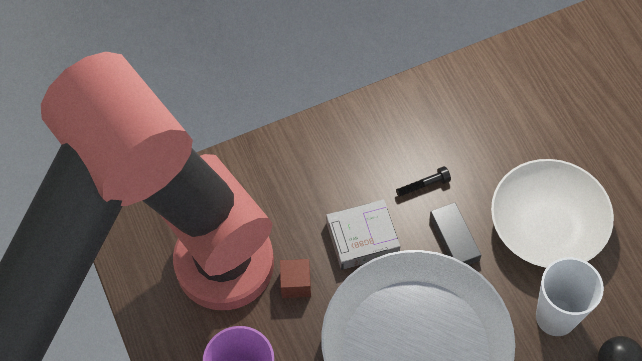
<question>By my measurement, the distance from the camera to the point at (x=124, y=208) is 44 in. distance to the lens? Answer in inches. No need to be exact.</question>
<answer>44 in</answer>
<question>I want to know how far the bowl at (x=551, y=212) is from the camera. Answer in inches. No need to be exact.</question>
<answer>43 in</answer>
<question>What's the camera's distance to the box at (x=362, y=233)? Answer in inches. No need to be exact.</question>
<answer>42 in</answer>
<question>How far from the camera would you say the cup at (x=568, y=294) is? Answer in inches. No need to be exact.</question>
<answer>41 in</answer>
